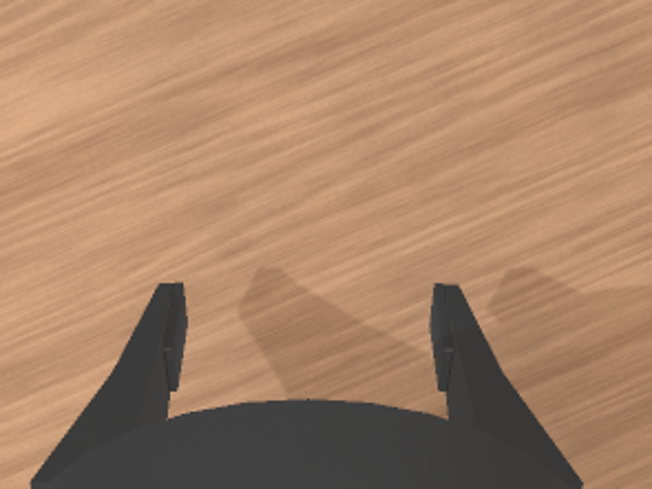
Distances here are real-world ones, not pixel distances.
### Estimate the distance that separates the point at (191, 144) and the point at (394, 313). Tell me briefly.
Close to 4.9 centimetres.

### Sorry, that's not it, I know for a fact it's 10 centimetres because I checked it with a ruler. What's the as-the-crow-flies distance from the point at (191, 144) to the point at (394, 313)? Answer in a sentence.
It's 10 centimetres.

